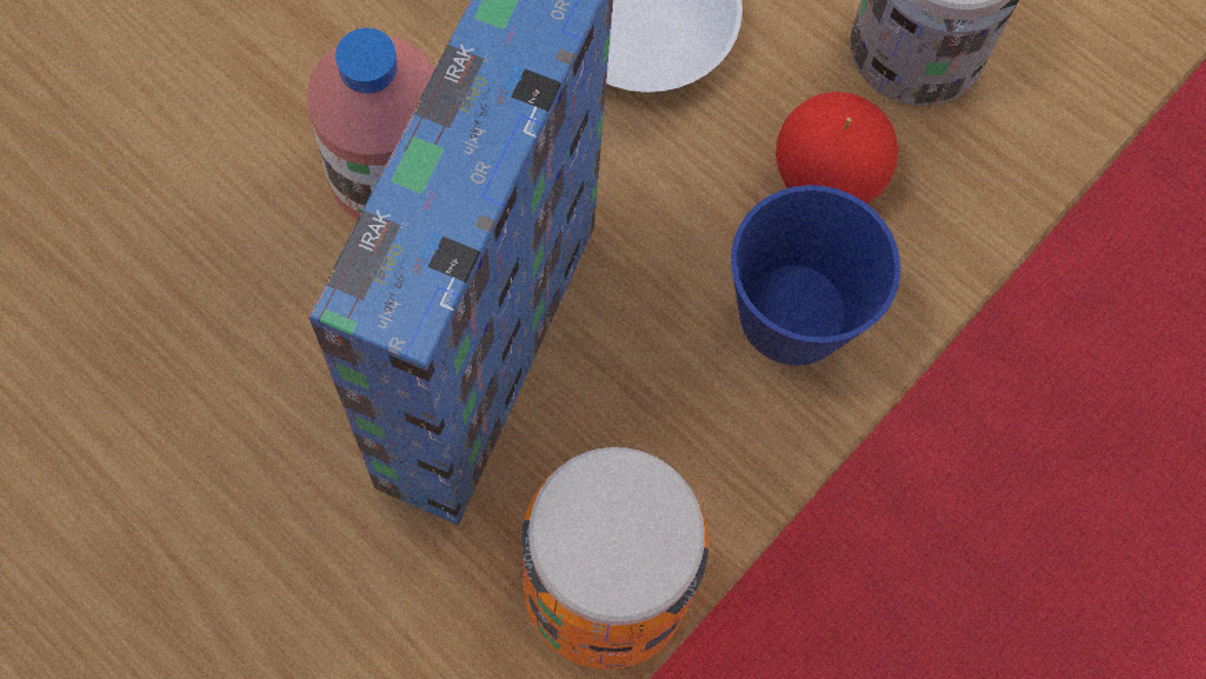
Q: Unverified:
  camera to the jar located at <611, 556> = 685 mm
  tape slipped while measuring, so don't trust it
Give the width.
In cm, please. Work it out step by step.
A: Depth ≈ 75.3 cm
Edge pixels: (522, 558), (707, 558)
Size in the image = 707 − 522 = 185 px
Focal length ≈ 1680 px
True size = depth × size in the image / focal length = 75.3 × 185 / 1680 = 8.3 cm
